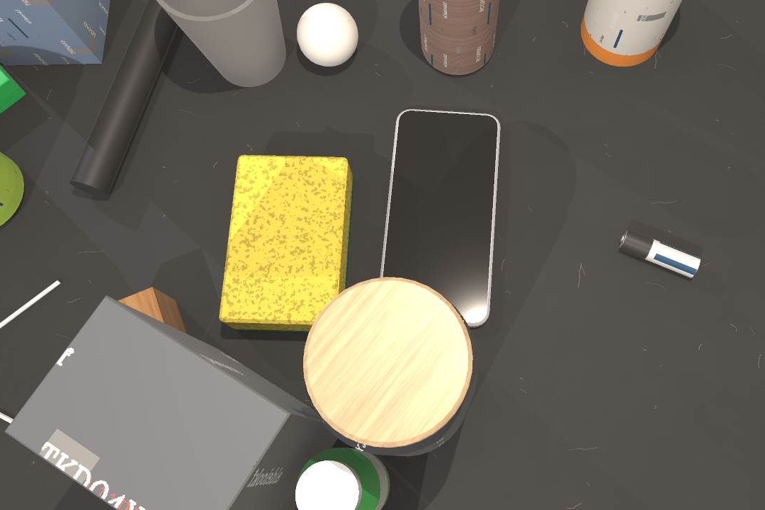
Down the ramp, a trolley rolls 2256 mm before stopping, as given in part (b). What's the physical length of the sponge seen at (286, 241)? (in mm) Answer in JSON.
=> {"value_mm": 114}
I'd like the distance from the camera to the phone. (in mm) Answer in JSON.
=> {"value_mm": 474}
